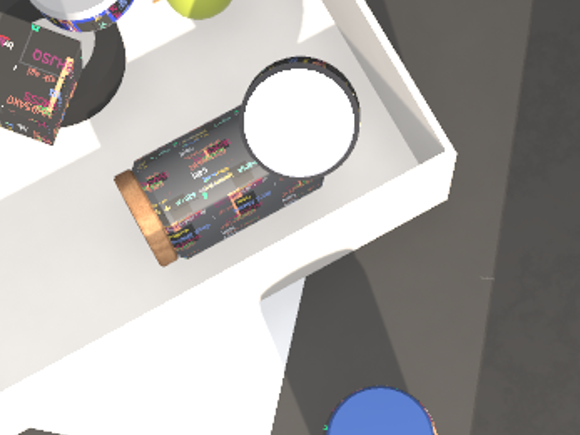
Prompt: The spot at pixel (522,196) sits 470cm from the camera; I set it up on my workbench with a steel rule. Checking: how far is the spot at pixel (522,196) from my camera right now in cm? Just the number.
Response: 470

